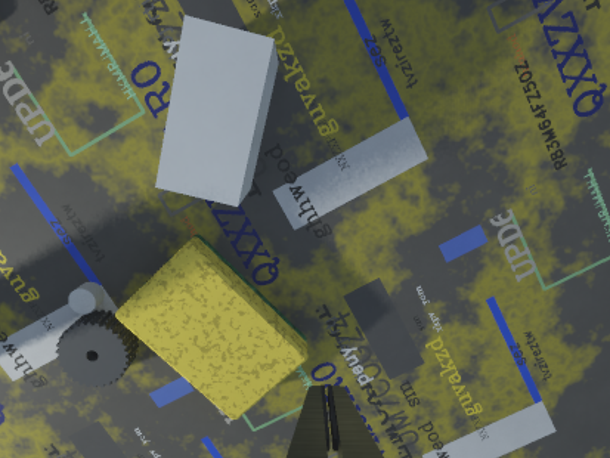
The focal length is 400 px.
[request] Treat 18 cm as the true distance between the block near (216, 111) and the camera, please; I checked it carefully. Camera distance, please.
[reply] 18 cm
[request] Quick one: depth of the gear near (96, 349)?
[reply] 25.2 cm
